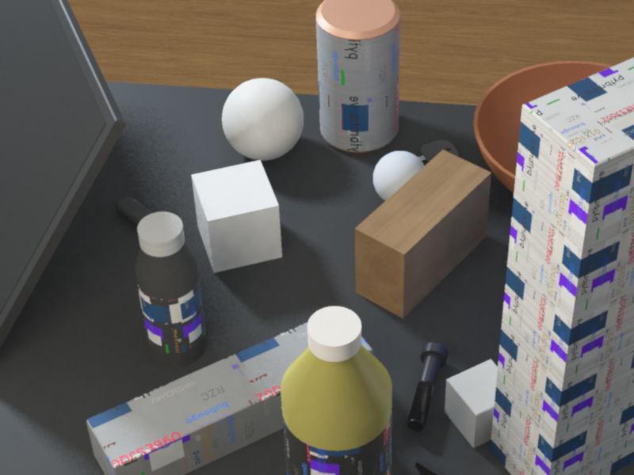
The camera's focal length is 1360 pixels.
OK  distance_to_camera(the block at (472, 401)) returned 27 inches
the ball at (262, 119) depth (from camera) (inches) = 32.7
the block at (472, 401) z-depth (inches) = 27
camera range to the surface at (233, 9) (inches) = 84.7
